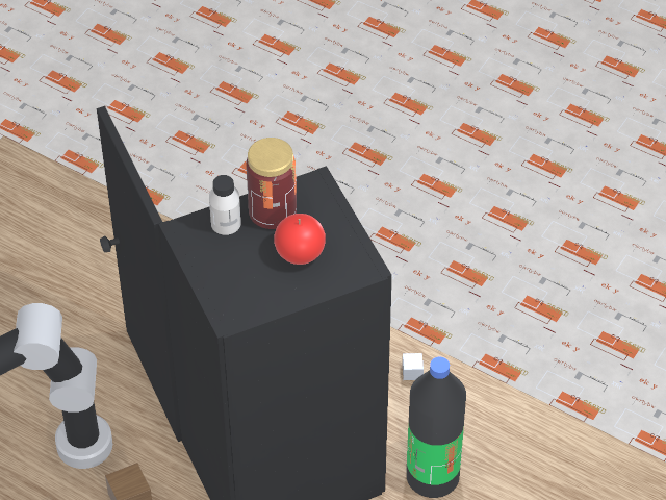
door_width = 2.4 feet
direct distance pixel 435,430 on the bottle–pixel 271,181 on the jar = 1.8 feet
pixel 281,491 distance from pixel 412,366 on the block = 1.3 feet
